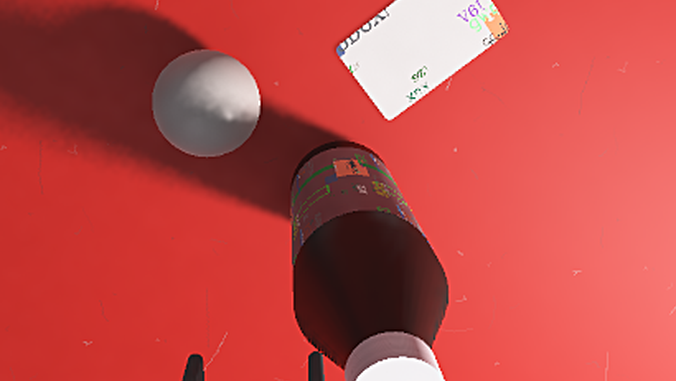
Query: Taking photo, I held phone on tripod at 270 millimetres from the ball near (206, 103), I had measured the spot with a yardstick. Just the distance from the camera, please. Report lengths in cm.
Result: 27
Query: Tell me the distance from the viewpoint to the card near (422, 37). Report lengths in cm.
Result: 32.3
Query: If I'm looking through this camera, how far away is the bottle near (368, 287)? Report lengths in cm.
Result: 19.9
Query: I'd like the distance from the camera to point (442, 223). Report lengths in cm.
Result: 36.5
